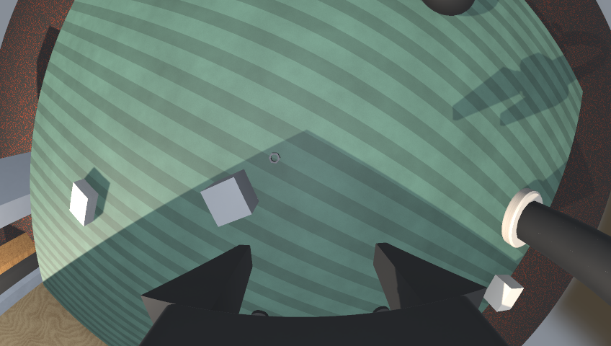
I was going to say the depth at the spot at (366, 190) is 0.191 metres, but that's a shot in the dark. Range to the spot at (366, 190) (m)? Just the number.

0.234

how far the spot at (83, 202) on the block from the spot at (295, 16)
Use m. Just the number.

0.348

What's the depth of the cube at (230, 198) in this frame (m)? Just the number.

0.196

